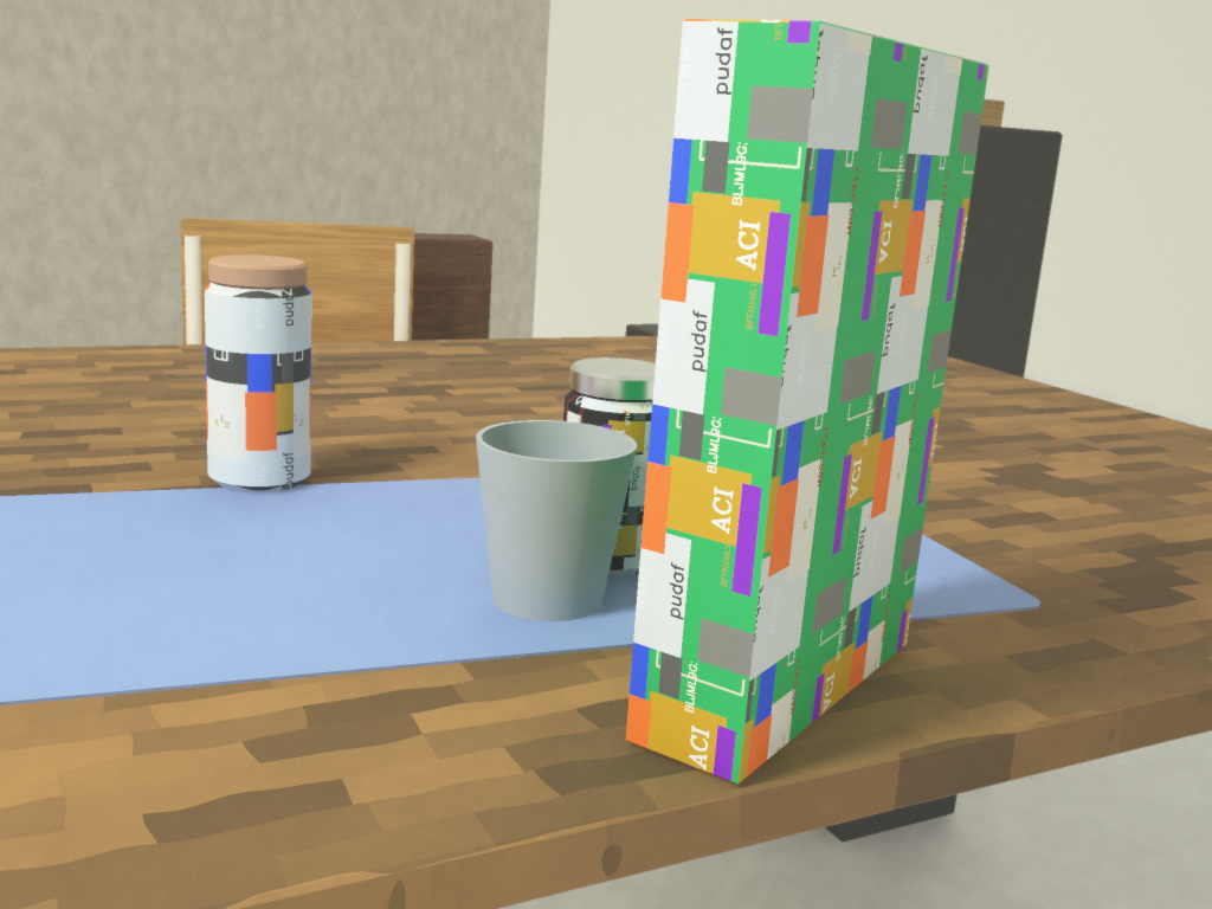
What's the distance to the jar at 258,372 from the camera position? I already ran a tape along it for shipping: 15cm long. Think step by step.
Actual size = 15.0 cm (given)
Opposite edges: (258, 256), (258, 491)
Size in the image = 491 - 256 = 235 px
Focal length ~ 1220 px
Depth = focal length * actual size / size in the image = 1220 * 15.0 / 235 = 77.9 cm
